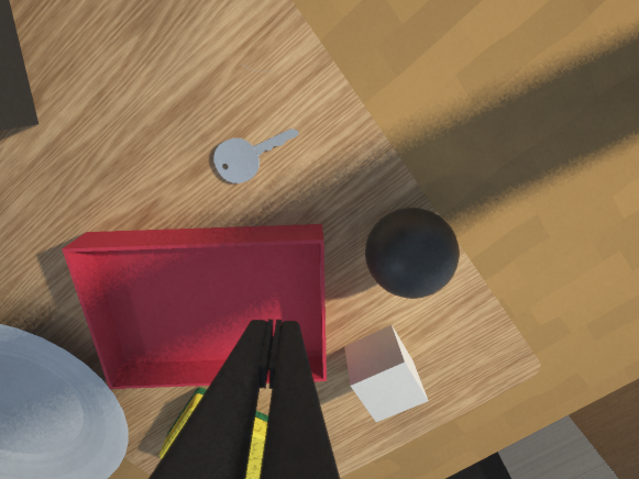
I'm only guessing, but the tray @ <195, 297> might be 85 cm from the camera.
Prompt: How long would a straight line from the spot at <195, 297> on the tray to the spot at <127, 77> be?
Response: 15 cm

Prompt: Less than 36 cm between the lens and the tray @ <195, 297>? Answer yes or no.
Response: yes

